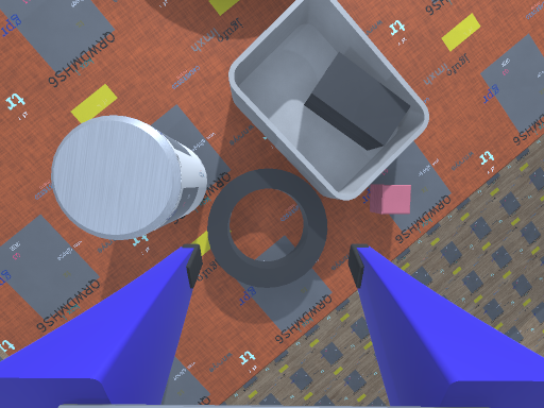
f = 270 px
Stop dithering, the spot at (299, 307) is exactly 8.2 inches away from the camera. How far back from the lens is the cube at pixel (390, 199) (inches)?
7.3
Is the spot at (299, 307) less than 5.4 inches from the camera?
no
